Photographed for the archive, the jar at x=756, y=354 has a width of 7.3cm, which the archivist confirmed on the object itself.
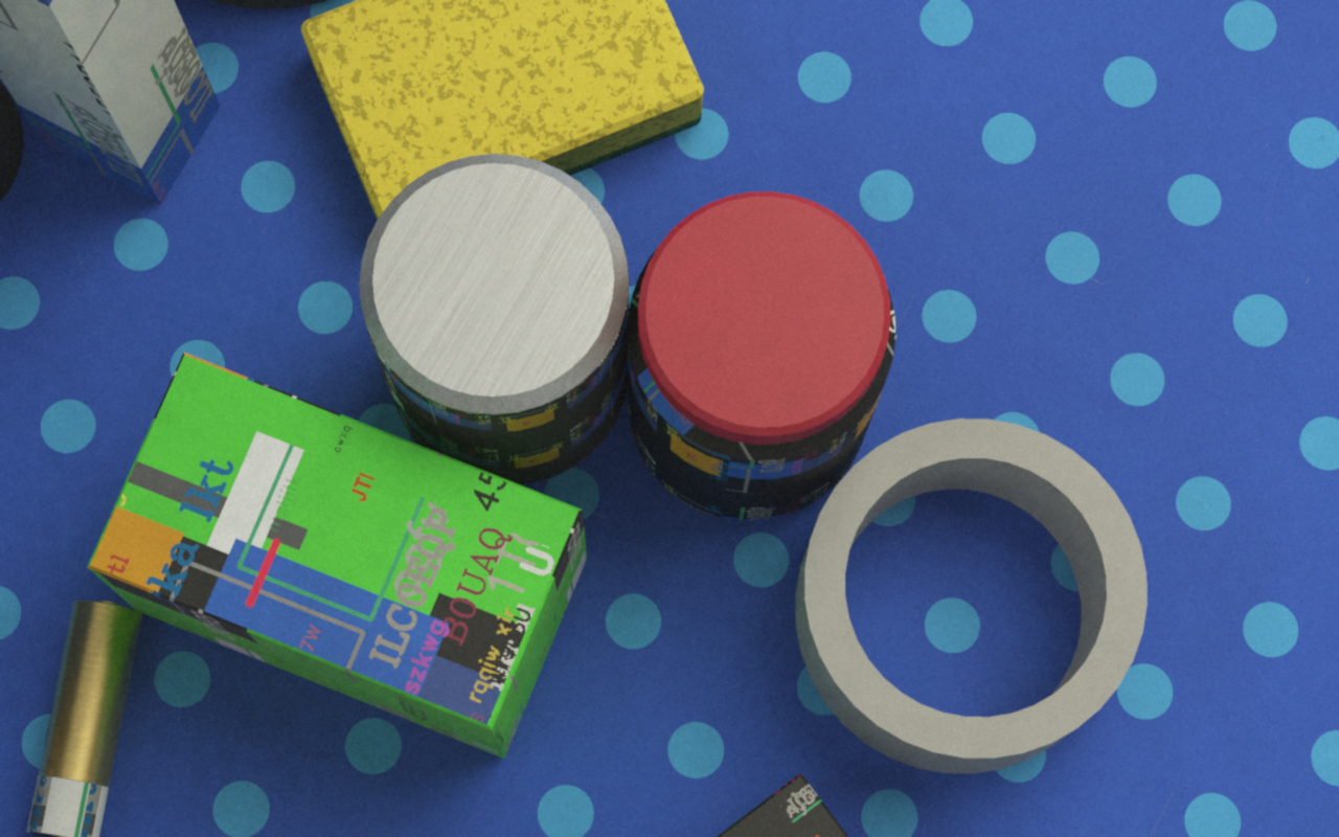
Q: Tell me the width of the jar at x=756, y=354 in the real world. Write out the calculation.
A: True size ≈ 7.3 cm (as stated)
So the width is 7.3 cm.
